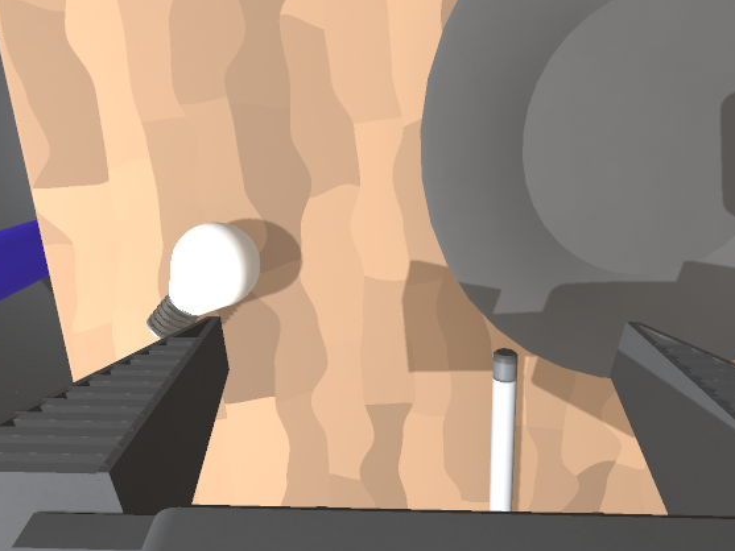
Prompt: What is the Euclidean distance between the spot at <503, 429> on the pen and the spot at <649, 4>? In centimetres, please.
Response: approx. 17cm

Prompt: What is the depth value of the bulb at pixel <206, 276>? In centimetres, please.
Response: approx. 16cm

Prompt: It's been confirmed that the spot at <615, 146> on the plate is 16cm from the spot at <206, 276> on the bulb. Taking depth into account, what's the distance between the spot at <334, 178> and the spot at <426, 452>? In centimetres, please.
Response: approx. 13cm

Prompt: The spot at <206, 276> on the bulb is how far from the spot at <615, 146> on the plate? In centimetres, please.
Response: 16cm

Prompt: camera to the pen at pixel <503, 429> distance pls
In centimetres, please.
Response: approx. 22cm

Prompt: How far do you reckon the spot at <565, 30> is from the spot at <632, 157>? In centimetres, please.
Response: approx. 6cm

